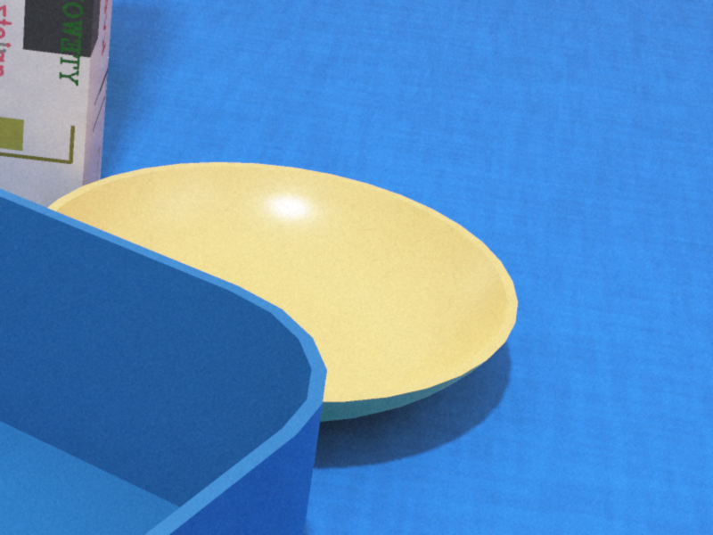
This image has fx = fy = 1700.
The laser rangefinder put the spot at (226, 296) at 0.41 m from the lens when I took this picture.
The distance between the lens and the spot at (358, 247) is 0.567 m.
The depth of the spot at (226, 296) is 0.41 m.
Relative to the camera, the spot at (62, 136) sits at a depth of 0.542 m.
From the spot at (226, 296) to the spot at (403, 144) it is 0.283 m.
